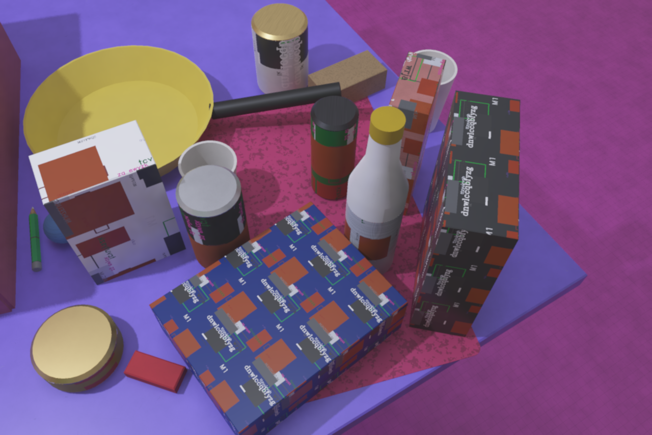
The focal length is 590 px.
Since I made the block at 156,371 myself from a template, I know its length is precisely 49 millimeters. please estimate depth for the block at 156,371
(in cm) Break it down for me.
Actual size ≈ 4.9 cm (your figure)
Edge pixels: (129, 362), (182, 380)
Size in pixels = √((182 − 129)² + (380 − 362)²) = 56 px
Distance = focal length × actual size / size in pixels = 590 × 4.9 / 56 = 51.6 cm
